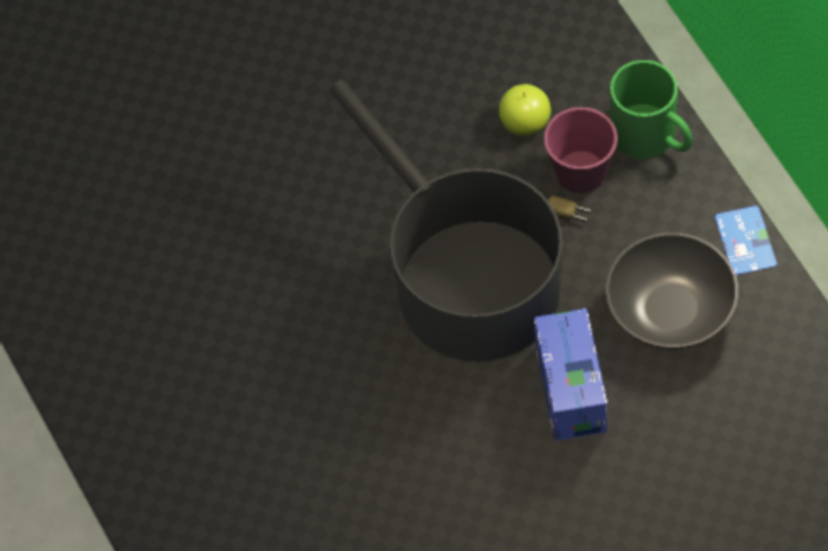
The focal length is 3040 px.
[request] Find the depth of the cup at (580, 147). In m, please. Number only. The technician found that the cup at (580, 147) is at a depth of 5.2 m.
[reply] 5.2
